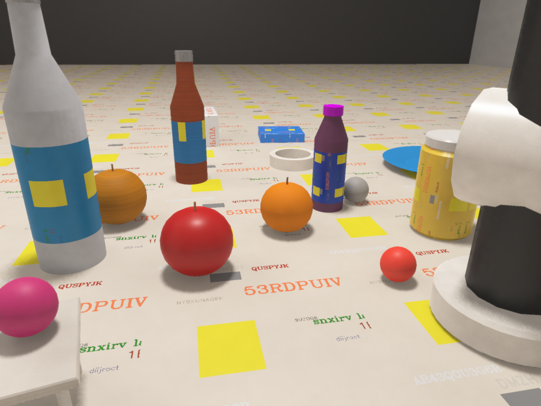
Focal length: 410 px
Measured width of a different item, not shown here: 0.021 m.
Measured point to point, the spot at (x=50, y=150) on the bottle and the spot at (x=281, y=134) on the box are 0.69 m apart.
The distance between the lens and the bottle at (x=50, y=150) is 0.42 m.
